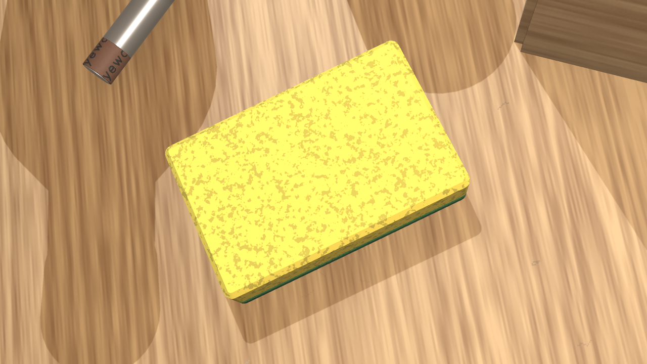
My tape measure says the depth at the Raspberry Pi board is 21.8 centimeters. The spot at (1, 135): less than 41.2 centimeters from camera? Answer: yep
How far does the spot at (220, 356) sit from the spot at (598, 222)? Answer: 15.5 centimeters
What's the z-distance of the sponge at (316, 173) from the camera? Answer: 28.5 centimeters
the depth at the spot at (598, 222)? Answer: 29.4 centimeters
